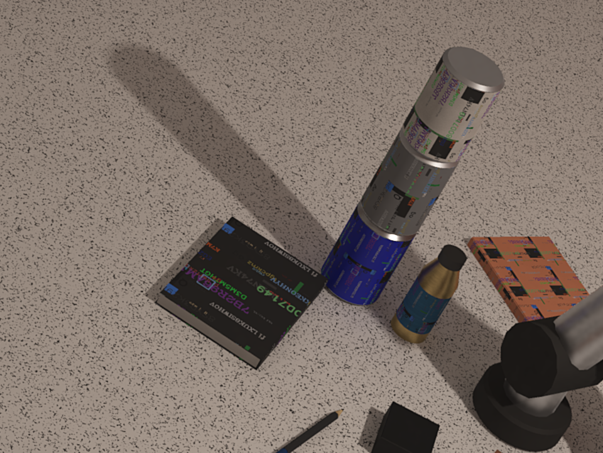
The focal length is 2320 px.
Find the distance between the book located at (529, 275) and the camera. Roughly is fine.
2.8 metres
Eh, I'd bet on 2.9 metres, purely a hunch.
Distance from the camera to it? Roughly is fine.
2.8 metres
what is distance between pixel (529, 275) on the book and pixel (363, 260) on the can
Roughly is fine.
0.3 metres
